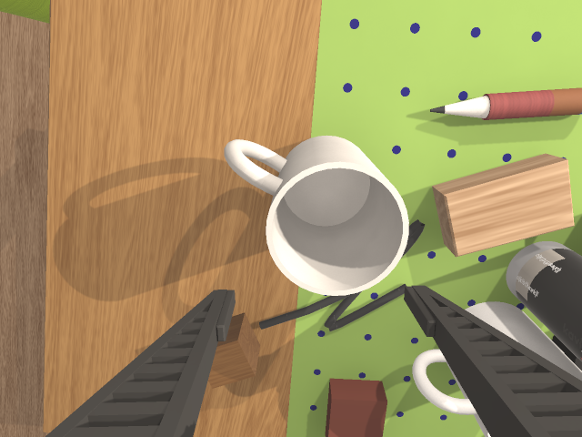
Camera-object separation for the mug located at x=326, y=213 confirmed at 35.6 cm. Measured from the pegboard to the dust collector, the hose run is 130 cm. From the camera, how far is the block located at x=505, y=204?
31.9 cm
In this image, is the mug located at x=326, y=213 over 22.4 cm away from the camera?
yep
